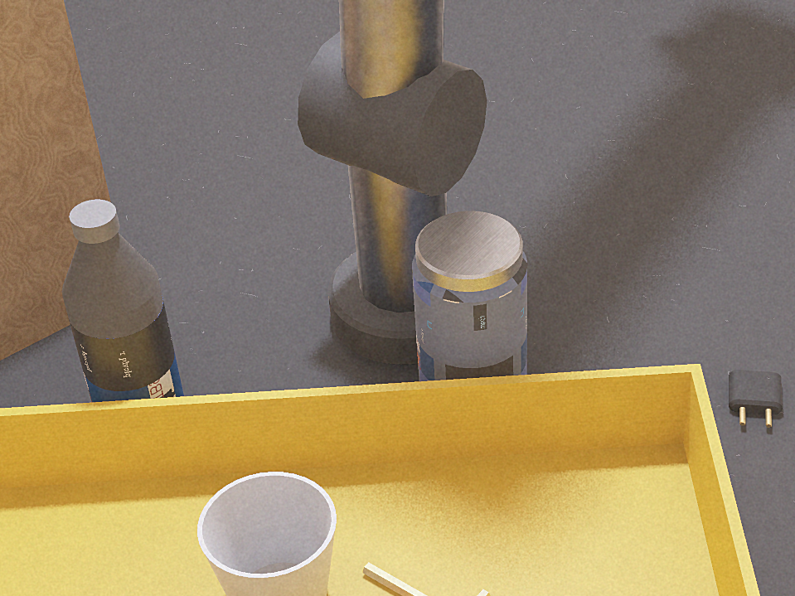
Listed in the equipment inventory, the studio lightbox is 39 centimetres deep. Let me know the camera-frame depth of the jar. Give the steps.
True size ≈ 11.7 cm
Opposite edges: (466, 212), (476, 377)
Size in pixels = √((476 − 466)² + (377 − 212)²) = 165 px
Focal length ≈ 1510 px
Depth = focal length × true size ÷ size in pixels = 1510 × 11.7 ÷ 165 = 107.1 cm
